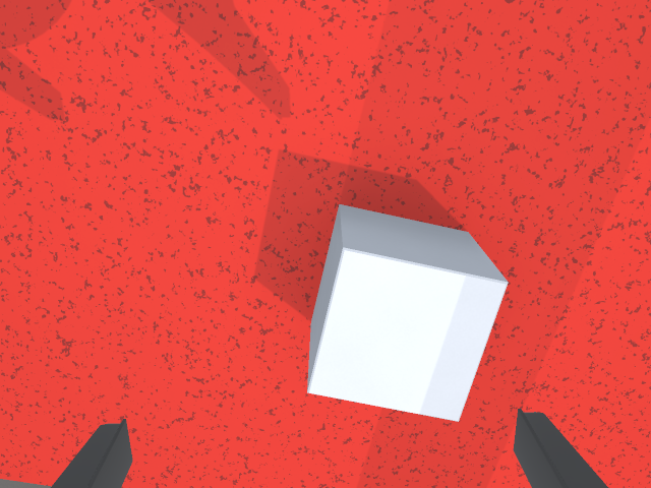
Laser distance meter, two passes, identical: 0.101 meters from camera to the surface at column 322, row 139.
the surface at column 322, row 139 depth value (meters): 0.101
